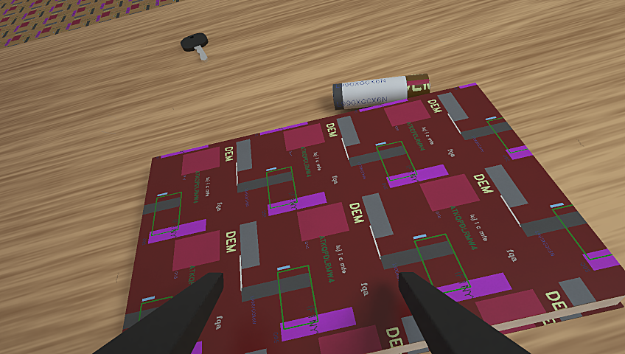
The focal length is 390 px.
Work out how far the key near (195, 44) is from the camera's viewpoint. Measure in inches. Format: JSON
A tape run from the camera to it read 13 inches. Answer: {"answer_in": 13}
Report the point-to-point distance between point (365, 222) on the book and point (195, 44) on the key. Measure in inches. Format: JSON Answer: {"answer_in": 9.5}
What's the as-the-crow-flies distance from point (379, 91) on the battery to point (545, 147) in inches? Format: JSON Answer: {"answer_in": 3.7}
